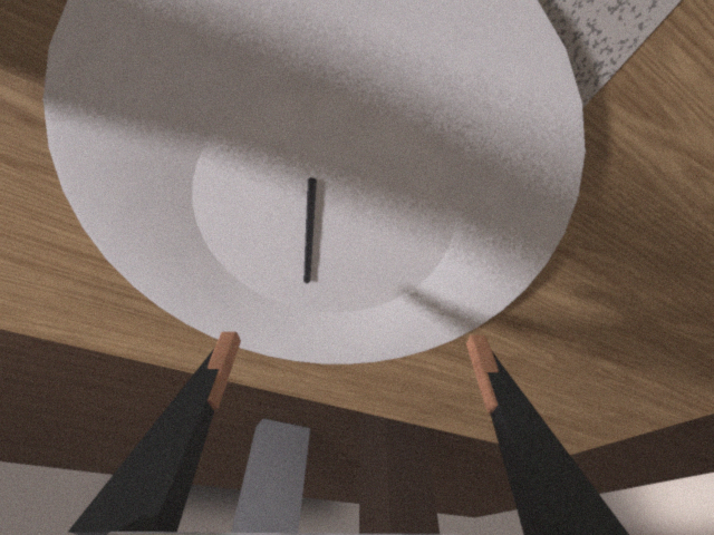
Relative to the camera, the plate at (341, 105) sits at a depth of 13.6 centimeters.
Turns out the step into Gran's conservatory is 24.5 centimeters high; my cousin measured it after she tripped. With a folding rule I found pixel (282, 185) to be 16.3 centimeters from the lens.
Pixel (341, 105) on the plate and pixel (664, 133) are 15.6 centimeters apart.
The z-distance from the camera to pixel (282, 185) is 16.3 centimeters.
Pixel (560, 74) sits 11.6 centimeters from the camera.
